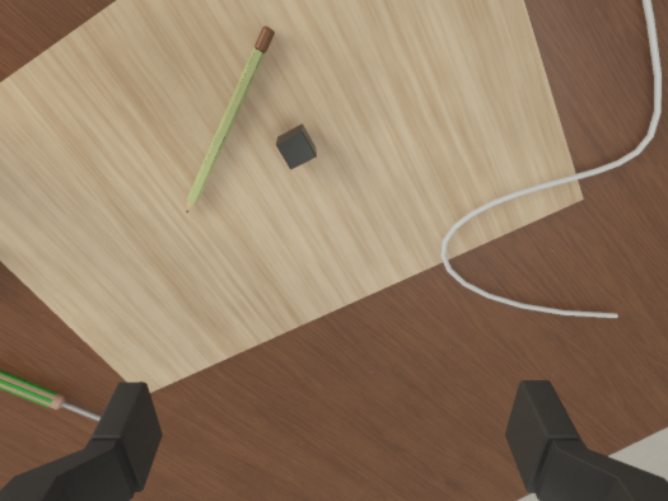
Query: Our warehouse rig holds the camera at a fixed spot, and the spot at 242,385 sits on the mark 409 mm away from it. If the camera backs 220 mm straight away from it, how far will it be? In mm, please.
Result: 629 mm
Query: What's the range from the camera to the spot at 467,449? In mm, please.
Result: 464 mm
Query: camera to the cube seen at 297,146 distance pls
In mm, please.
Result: 281 mm
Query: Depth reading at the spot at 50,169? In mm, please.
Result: 300 mm
